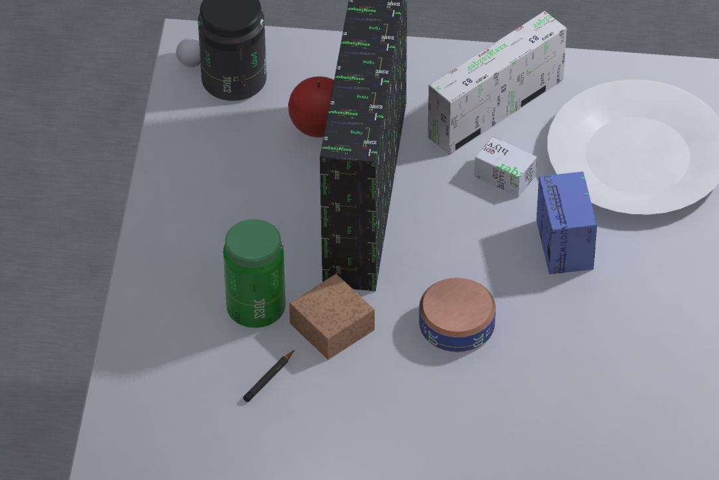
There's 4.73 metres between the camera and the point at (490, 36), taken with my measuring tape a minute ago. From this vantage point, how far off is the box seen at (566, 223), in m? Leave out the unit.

3.53

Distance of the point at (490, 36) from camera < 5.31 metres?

Yes.

